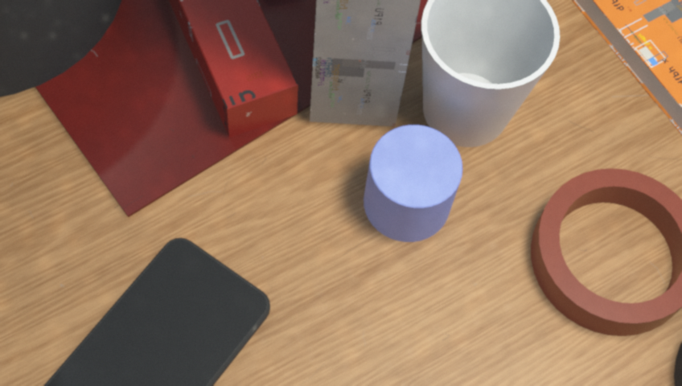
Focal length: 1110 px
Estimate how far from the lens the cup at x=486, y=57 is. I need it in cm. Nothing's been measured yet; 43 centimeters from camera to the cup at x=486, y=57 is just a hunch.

71.5 centimeters

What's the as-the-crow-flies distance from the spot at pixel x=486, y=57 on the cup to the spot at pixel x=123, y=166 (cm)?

24.2 centimeters

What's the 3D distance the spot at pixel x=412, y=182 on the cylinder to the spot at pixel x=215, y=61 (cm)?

14.7 centimeters

